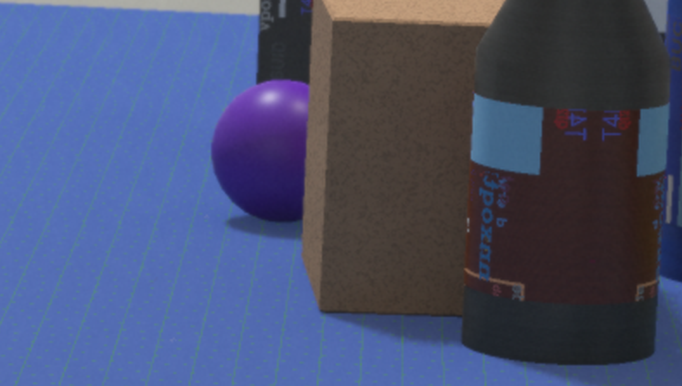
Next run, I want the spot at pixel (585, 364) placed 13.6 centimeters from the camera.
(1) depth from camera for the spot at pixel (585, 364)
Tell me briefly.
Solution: Somewhere near 113 centimeters.
